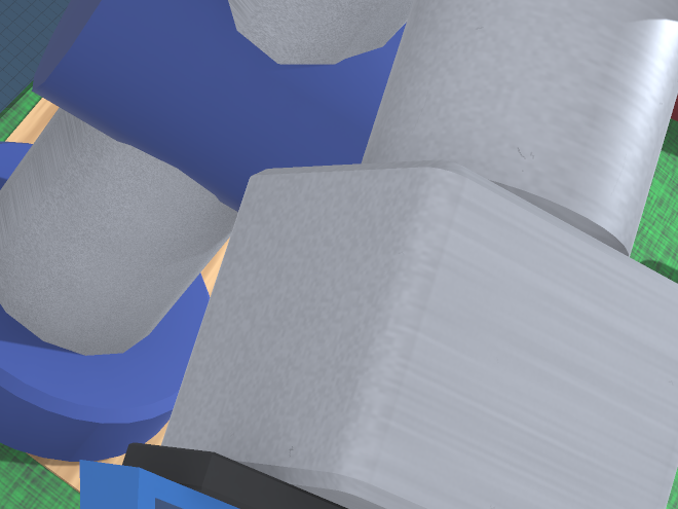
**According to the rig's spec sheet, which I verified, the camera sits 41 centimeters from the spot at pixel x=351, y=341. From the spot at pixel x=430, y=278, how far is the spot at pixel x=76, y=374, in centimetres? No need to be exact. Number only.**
63

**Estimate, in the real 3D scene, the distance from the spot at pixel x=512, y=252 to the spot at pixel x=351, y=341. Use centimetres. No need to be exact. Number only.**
3

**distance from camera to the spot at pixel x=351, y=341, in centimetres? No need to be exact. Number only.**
41

